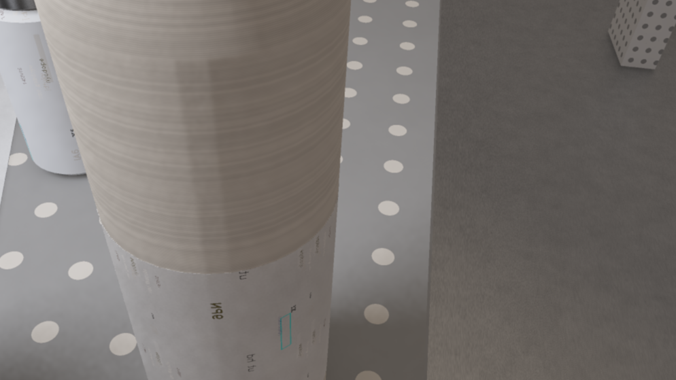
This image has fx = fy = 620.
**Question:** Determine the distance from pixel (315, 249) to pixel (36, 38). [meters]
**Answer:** It's about 0.264 metres.

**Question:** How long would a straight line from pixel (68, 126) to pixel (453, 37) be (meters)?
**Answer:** Estimated: 2.217 metres.

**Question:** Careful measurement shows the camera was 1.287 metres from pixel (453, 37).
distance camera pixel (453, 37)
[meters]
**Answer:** It's 1.287 metres.

